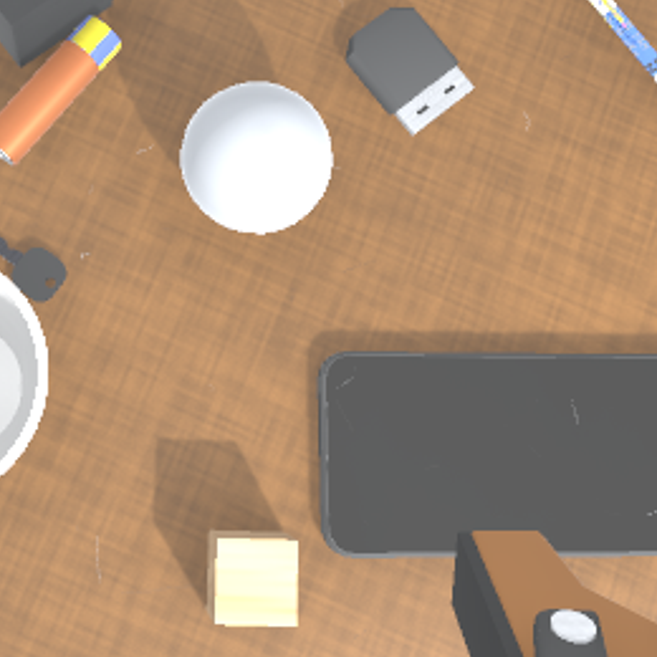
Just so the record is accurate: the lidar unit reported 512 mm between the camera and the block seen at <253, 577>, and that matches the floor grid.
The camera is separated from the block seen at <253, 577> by 512 mm.
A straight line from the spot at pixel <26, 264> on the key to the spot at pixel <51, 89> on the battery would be 93 mm long.
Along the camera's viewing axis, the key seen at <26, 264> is 534 mm out.
